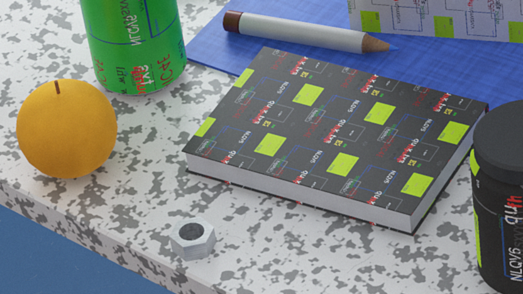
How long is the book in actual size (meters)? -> ~0.17 metres
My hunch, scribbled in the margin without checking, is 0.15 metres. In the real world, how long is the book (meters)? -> ~0.17 metres
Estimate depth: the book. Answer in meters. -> ~1.59 metres
